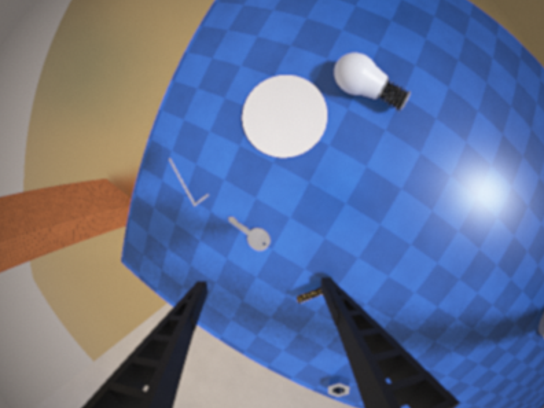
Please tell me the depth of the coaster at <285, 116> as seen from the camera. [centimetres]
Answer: 23.2
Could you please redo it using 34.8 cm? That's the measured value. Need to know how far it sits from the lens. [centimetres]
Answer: 34.8
